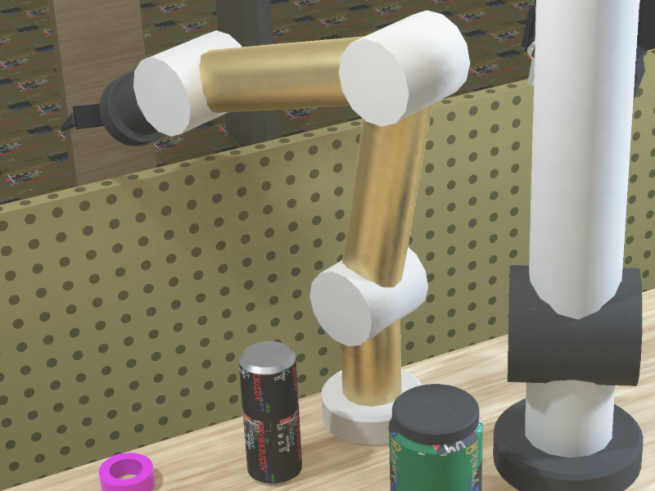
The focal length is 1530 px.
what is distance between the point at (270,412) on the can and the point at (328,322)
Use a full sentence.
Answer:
The straight-line distance between the point at (270,412) on the can and the point at (328,322) is 0.11 metres.
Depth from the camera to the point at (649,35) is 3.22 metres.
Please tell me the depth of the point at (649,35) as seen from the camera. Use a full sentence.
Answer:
In camera coordinates, the point at (649,35) has a depth of 3.22 metres.
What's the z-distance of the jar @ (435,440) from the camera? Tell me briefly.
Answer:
The depth at the jar @ (435,440) is 1.32 metres.
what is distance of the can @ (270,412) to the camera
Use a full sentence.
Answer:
The can @ (270,412) has a depth from the camera of 1.41 metres.
